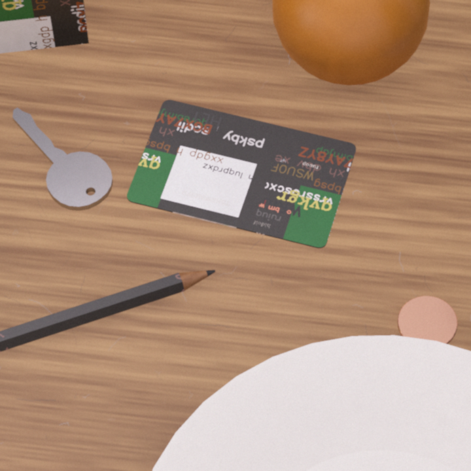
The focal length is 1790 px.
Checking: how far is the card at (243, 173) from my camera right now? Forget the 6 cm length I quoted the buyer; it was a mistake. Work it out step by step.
Physical span ~ 8.6 cm
Endpoints: (145, 149), (341, 197)
Apparent span = sqrt((341 - 145)**2 + (197 - 149)**2) = 202 px
Depth = focal length * physical span / apparent span = 1790 * 8.6 / 202 = 76.2 cm
